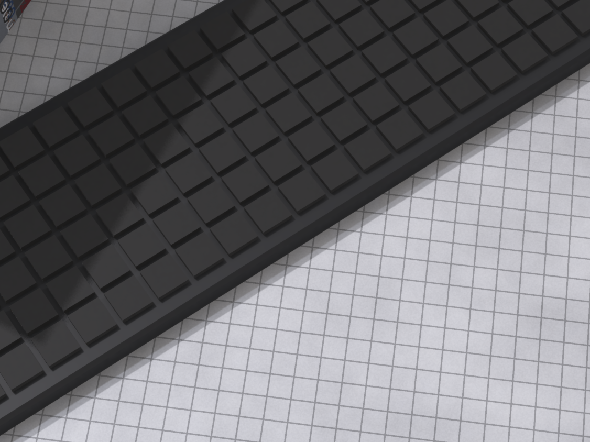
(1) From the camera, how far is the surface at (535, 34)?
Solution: 72.9cm.
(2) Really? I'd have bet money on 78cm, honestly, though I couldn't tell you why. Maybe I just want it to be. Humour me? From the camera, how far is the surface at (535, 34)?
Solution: 72.9cm.
